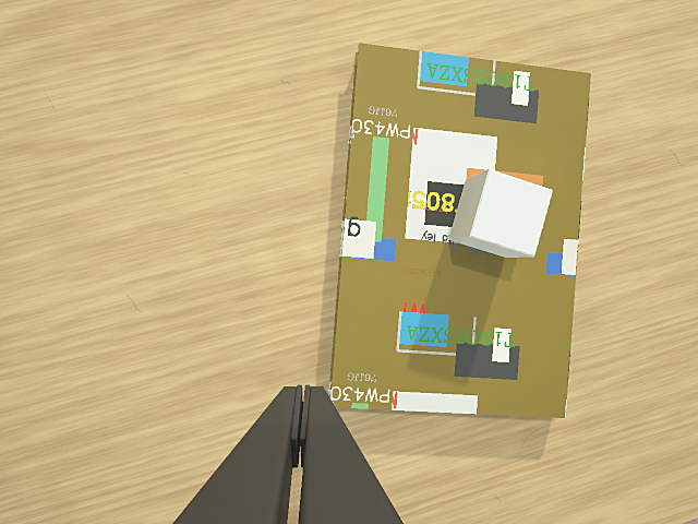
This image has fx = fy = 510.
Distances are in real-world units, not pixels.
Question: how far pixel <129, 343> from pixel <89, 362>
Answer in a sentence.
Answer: That's roughly 2 centimetres.

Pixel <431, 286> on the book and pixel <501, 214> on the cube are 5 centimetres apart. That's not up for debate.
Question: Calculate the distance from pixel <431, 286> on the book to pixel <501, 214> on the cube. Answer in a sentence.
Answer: It's 5 centimetres.

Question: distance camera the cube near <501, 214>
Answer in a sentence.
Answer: It's 21.9 centimetres away.

